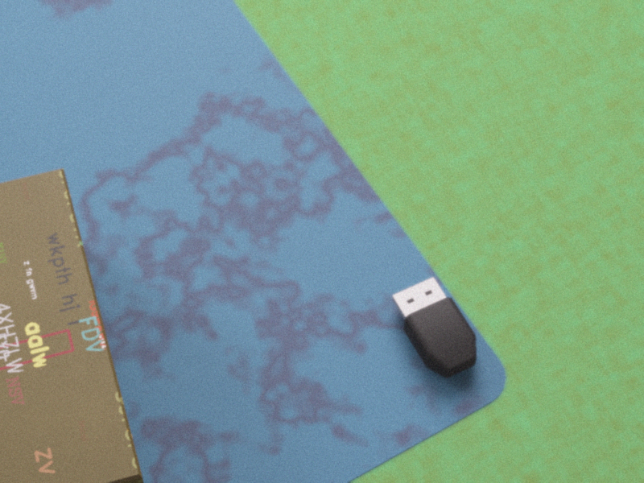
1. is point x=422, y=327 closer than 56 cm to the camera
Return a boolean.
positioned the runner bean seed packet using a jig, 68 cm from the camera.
true
